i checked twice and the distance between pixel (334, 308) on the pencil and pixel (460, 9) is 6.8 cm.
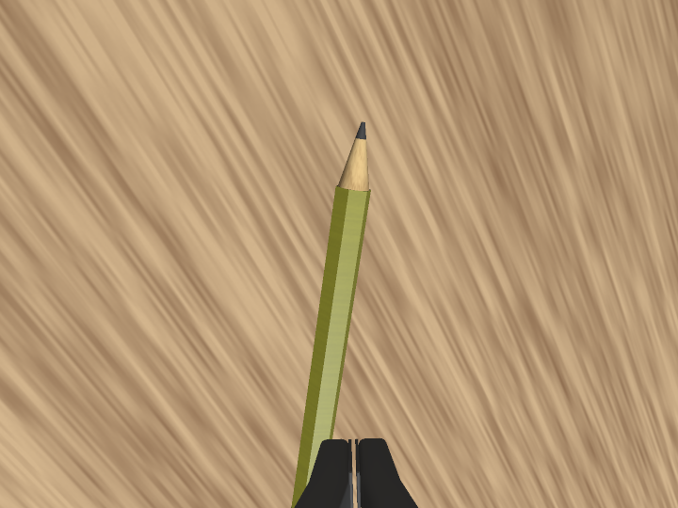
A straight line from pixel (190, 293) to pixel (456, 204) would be 6.3 cm long.
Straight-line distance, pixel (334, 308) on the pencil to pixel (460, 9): 6.8 cm.
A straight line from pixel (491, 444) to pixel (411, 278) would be 5.6 cm long.
